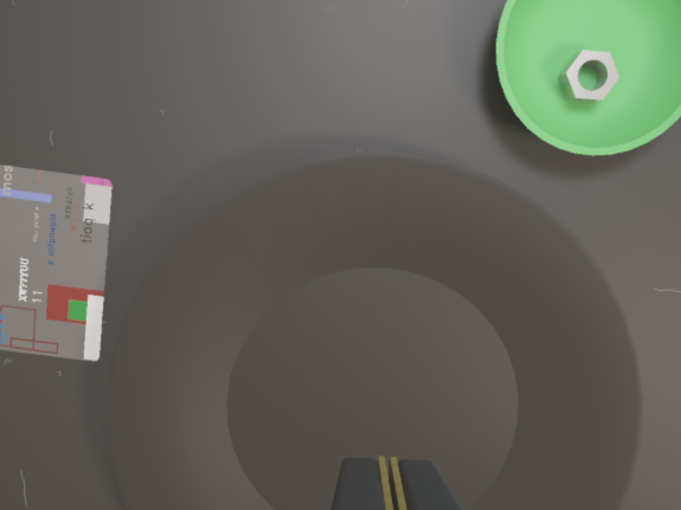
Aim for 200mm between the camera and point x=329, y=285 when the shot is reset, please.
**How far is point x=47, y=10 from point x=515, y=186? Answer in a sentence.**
I get 218mm.

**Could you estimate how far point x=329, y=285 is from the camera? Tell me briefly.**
Somewhere near 265mm.

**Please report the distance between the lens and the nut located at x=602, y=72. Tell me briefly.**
247mm, roughly.

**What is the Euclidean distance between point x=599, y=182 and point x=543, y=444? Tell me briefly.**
Roughly 124mm in a straight line.

